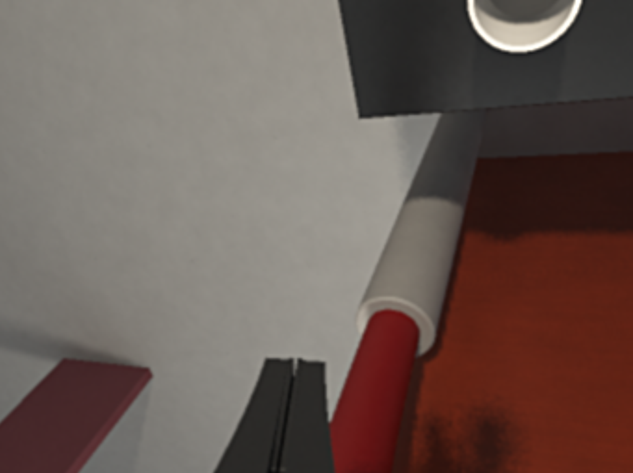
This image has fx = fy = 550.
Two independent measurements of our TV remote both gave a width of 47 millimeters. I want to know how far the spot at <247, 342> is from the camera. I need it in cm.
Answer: about 180.5 cm
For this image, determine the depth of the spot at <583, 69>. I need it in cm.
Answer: about 41.4 cm
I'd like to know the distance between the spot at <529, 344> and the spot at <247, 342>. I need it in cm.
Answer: about 123.1 cm
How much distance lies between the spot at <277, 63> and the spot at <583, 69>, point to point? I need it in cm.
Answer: about 91.3 cm
